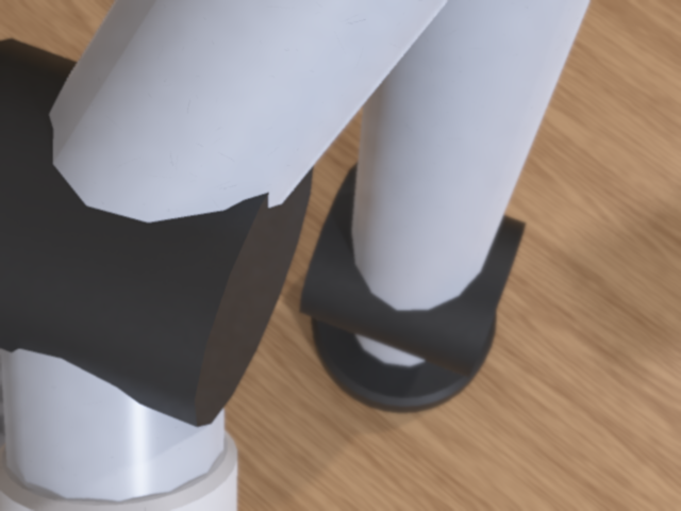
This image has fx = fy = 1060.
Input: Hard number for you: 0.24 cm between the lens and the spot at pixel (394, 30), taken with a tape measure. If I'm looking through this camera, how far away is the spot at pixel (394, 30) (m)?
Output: It looks closer to 0.24 m, so I'd double-check that 0.24 cm.
